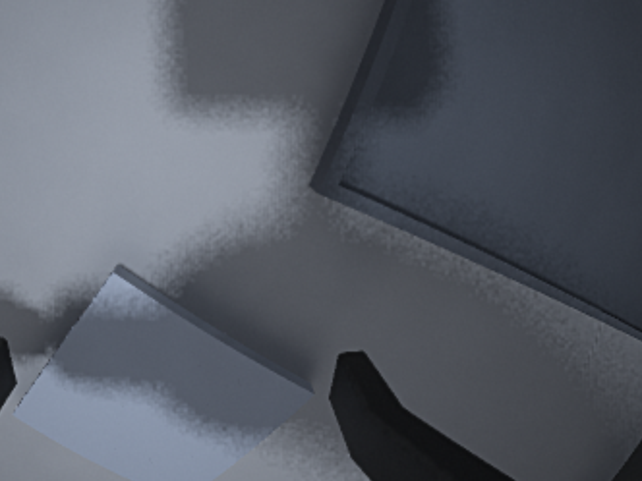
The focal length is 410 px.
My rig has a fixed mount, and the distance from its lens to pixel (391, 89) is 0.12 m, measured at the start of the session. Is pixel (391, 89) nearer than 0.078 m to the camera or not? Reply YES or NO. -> NO.
